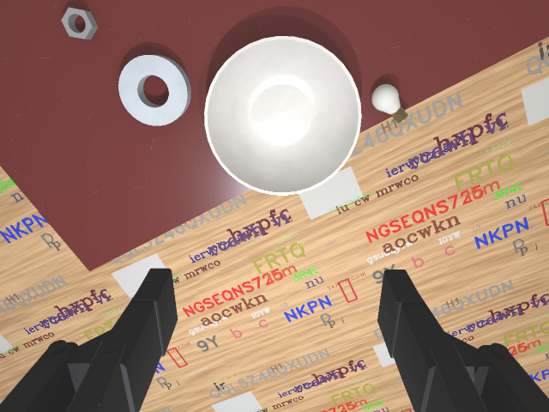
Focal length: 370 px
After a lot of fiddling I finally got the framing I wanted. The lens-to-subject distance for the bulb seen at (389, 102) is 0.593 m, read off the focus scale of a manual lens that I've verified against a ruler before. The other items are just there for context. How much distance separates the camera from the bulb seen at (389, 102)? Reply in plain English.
Depth: 0.593 m.
